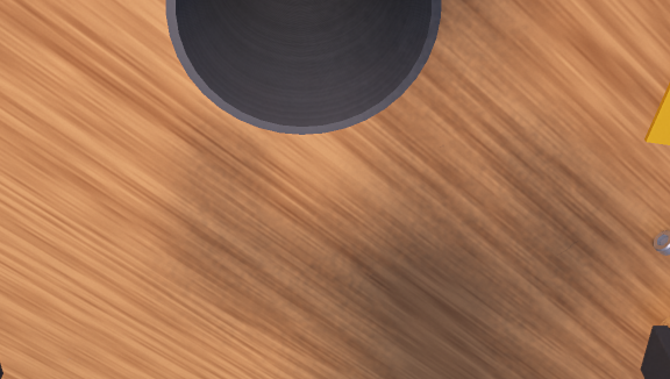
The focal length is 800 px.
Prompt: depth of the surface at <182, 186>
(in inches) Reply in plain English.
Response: Roughly 15.6 in.

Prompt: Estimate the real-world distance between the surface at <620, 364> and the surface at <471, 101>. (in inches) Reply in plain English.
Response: That's roughly 8 in.

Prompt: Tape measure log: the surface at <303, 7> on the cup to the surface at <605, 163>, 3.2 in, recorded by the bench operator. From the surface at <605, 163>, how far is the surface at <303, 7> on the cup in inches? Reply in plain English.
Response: It comes to 3.2 in.

